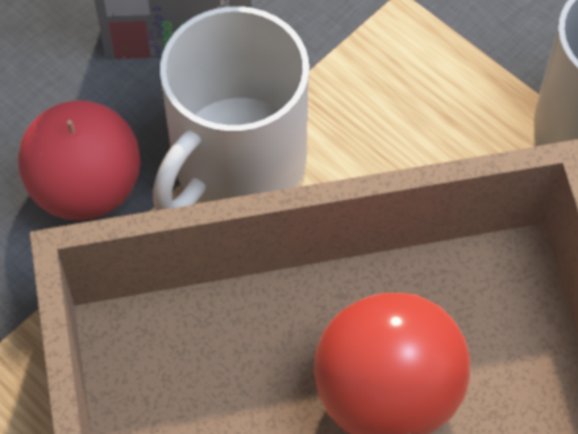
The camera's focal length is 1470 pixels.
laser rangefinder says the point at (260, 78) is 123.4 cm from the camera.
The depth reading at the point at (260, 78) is 123.4 cm.
